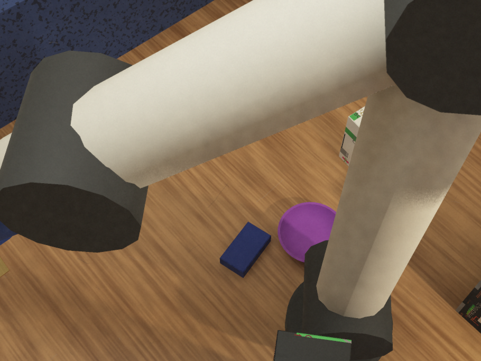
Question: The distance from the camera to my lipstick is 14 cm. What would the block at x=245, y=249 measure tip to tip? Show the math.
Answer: Distance from the camera ≈ 76.7 cm
Opposite edges: (230, 269), (260, 229)
Size in the image = √((260 − 230)² + (269 − 229)²) = 50 px
Focal length ≈ 630 px
True size = distance from the camera × size in the image / focal length = 76.7 × 50 / 630 = 6.1 cm
